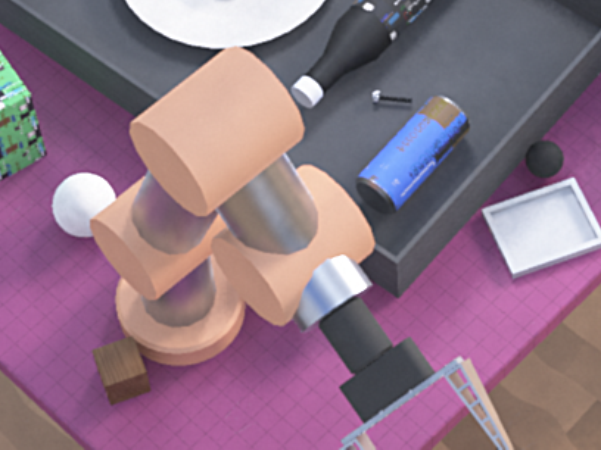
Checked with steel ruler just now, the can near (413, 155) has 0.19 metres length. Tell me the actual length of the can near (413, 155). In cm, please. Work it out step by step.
Real size ≈ 19.0 cm, as given
Answer: 19.0 cm
